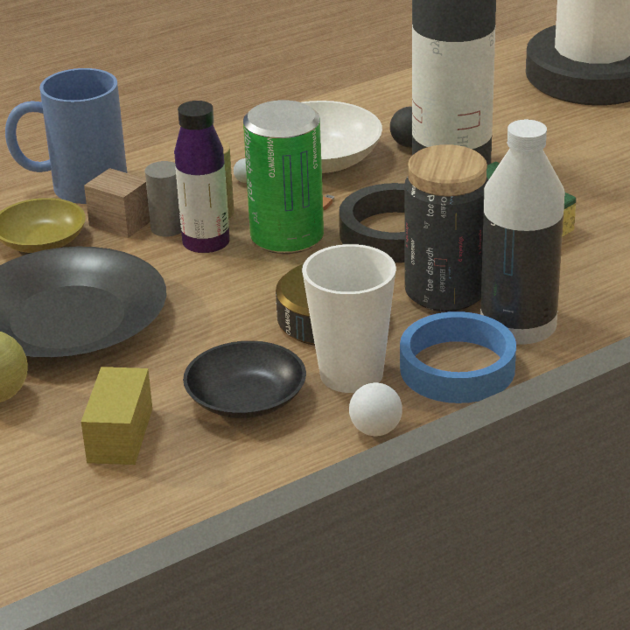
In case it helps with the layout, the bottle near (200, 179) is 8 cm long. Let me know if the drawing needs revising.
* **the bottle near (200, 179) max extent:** 8 cm.
